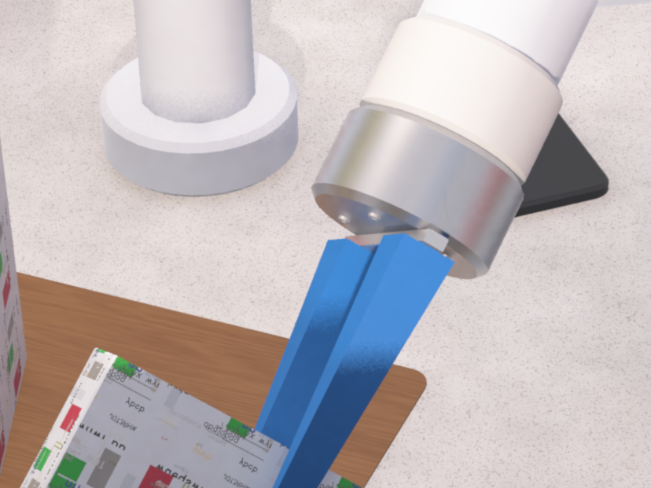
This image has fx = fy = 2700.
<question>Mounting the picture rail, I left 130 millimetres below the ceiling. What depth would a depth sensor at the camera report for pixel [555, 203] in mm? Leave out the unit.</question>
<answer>1430</answer>
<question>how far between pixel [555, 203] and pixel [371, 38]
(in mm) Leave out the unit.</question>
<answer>199</answer>
